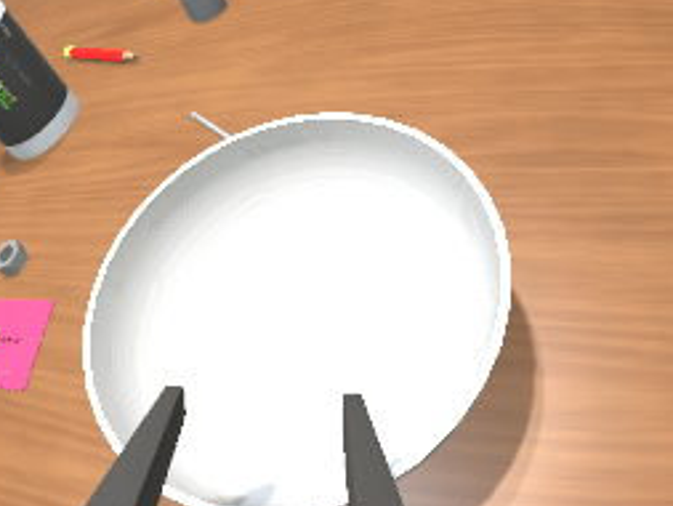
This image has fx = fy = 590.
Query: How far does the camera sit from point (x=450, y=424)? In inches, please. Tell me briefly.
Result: The distance from the camera to point (x=450, y=424) is 6.1 inches.
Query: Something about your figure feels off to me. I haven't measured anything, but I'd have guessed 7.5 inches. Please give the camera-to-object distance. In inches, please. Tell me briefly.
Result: The camera sees point (x=450, y=424) at a depth of 6.1 inches.
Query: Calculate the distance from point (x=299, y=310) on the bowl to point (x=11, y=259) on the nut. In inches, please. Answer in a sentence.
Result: The 3D distance between point (x=299, y=310) on the bowl and point (x=11, y=259) on the nut comes to 7.4 inches.
